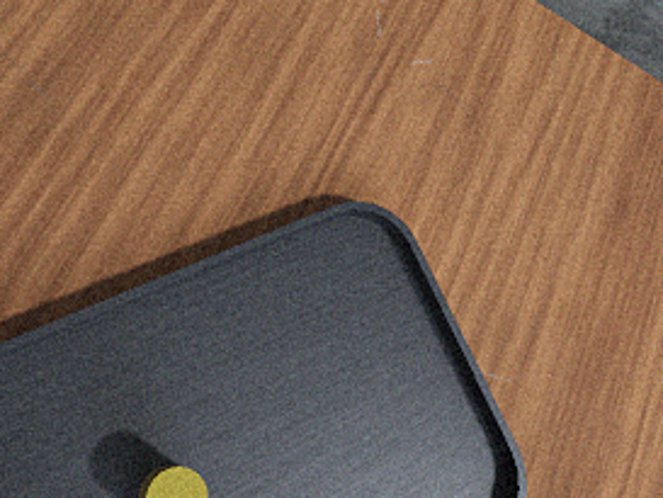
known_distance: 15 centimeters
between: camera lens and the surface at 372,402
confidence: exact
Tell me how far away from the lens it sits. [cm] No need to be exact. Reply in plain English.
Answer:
15 centimeters.
